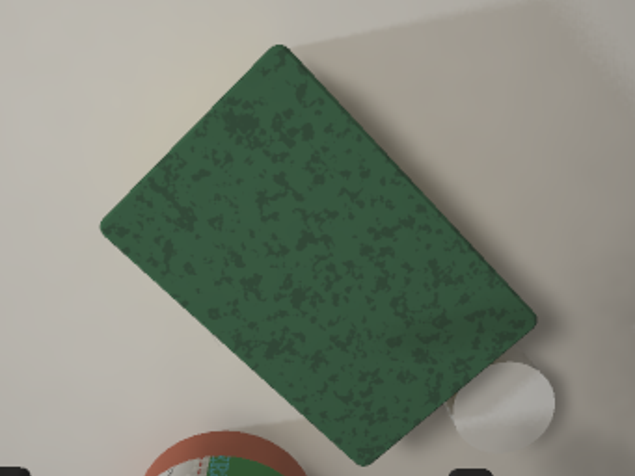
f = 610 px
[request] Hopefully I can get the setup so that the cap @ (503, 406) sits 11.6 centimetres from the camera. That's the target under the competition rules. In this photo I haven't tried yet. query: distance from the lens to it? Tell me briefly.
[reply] Estimated at 20 centimetres.
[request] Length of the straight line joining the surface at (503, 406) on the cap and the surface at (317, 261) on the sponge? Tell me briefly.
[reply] The distance is about 8.6 centimetres.
